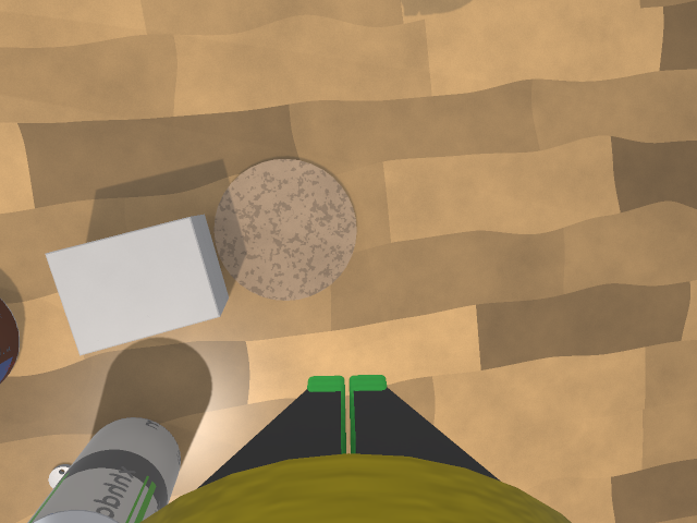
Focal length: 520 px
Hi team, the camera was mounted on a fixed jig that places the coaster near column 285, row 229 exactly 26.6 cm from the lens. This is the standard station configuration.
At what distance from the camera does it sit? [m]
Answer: That's 0.266 metres.
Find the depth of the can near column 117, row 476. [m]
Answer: 0.211 metres.
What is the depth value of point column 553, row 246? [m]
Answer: The depth is 0.291 metres.
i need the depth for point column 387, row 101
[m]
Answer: That's 0.269 metres.
